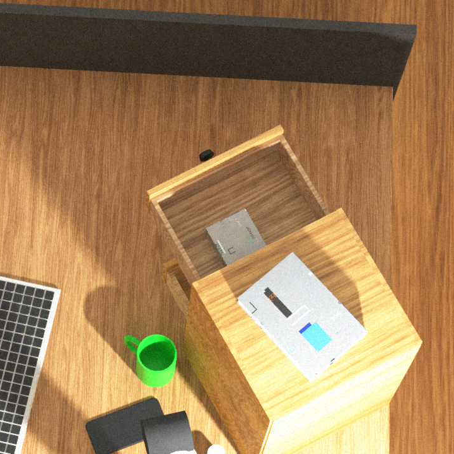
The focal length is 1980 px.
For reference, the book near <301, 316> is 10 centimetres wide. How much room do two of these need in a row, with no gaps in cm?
20 cm.
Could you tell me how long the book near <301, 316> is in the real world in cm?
14 cm.
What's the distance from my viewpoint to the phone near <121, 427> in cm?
283 cm.
